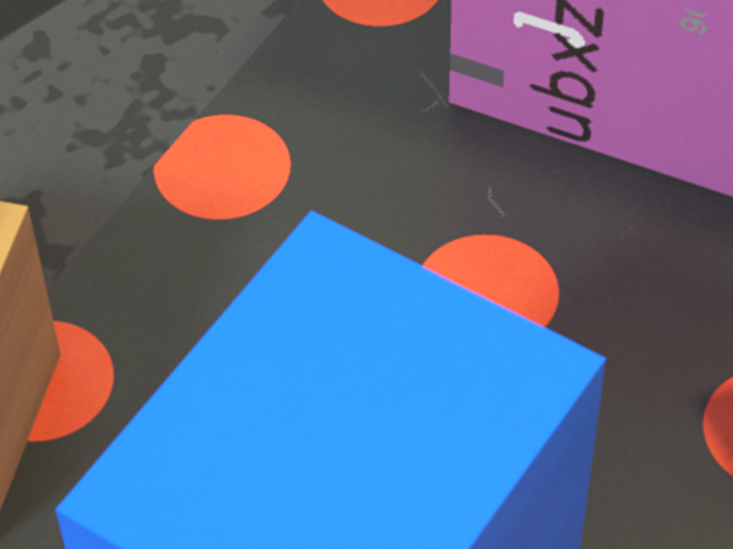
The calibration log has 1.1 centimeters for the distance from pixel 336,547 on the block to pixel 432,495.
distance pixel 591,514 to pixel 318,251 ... 6.2 centimeters
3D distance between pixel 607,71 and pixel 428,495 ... 10 centimeters
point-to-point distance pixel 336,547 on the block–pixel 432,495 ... 1.1 centimeters
